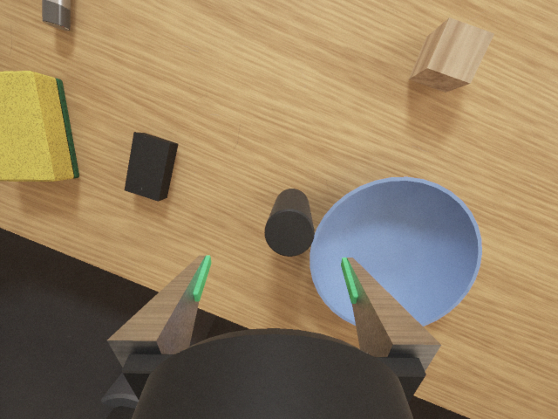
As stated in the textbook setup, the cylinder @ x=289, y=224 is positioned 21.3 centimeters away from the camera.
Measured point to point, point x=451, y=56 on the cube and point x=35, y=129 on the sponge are 42 centimeters apart.
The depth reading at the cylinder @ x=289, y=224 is 21.3 centimeters.
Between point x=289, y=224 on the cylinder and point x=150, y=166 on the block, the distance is 18.7 centimeters.
